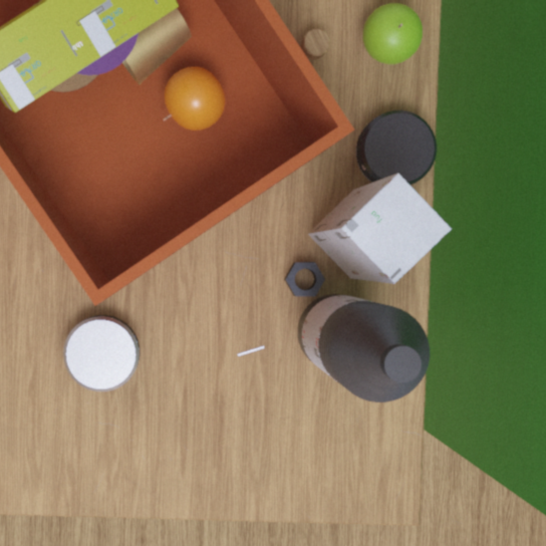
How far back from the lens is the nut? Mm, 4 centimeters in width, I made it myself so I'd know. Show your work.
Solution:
Actual size ≈ 4.0 cm (given)
Opposite edges: (284, 279), (324, 279)
Size in pixels = 324 - 284 = 40 px
Focal length ≈ 900 px
Depth = focal length · actual size / size in pixels = 900 · 4.0 / 40 = 90.0 cm
